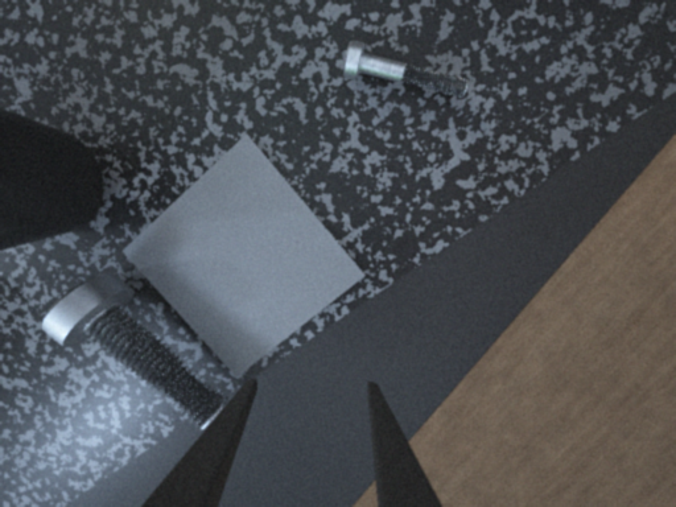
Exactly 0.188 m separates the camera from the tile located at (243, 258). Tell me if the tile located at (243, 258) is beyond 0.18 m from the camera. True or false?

true

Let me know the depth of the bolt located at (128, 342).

0.173 m

